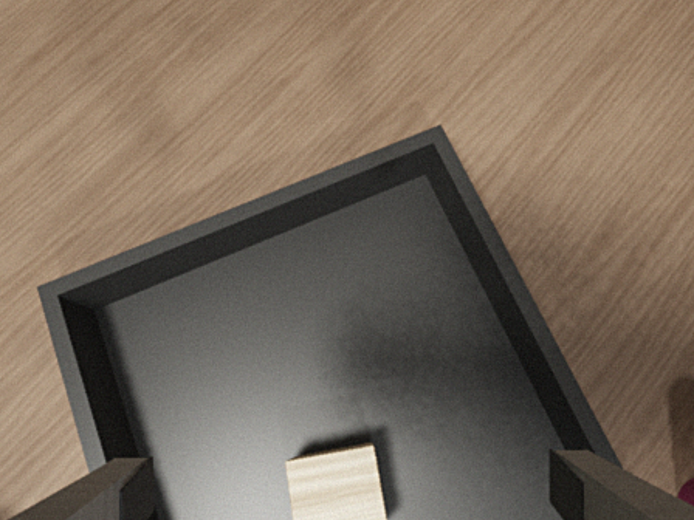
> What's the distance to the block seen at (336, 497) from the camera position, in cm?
25.7 centimetres.
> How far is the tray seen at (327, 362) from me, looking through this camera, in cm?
30.7 centimetres.
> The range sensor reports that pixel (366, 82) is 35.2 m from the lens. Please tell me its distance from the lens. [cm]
35.2 m can't be right. It looks like about 35.2 centimetres.
